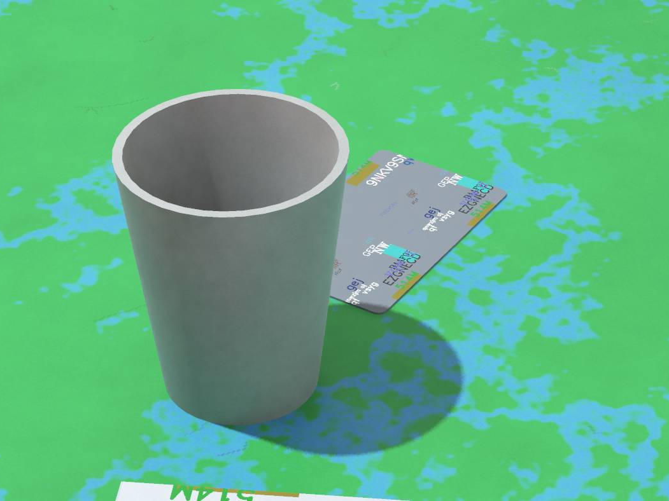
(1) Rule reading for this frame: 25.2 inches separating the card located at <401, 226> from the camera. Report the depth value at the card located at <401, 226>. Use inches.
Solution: It's 25.2 inches away.
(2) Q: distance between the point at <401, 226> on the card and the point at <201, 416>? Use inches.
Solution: I get 4 inches.
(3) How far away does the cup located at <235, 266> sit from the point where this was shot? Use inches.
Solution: 20.9 inches.
